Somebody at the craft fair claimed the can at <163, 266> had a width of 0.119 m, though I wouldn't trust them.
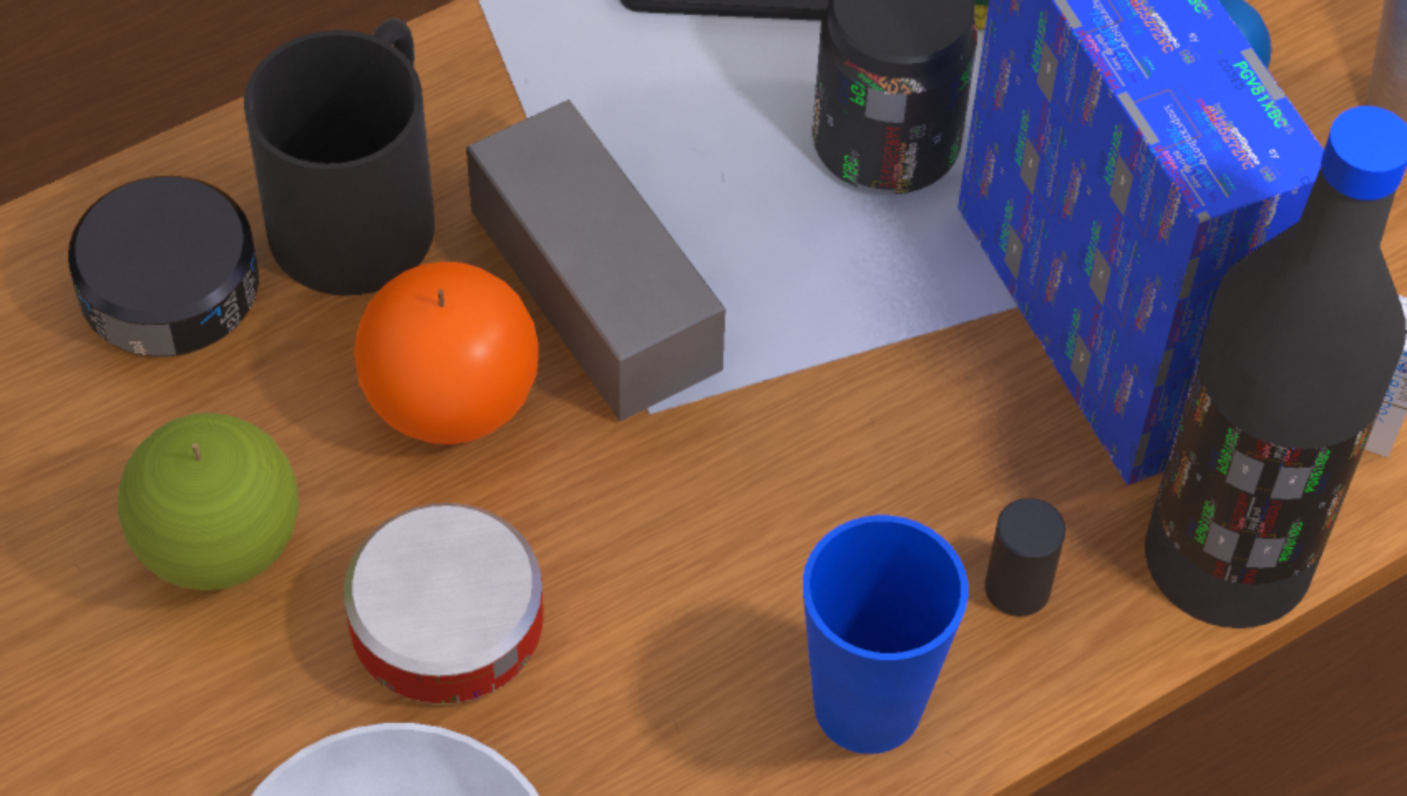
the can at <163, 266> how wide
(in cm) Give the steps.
Distance ~ 133.6 cm
Edge pixels: (73, 282), (254, 249)
Apparent size = sqrt((254 - 73)**2 + (282 - 249)**2) = 184 px
Focal length ~ 2910 px
Real size = distance * apparent size / focal length = 133.6 * 184 / 2910 = 8.4 cm
